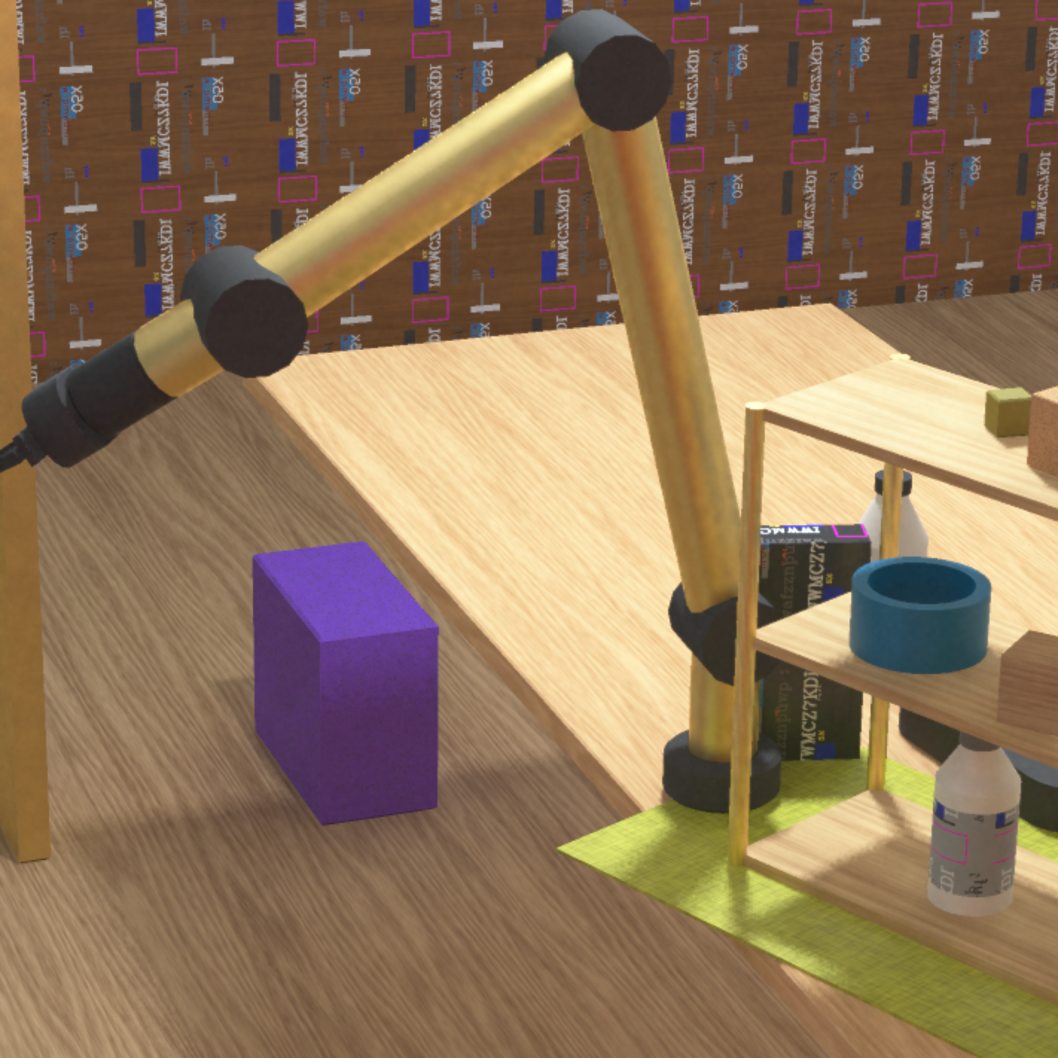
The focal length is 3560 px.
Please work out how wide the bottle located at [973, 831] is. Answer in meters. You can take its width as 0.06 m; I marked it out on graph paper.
0.06
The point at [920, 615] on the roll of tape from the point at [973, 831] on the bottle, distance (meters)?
0.16
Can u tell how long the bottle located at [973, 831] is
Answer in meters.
0.13
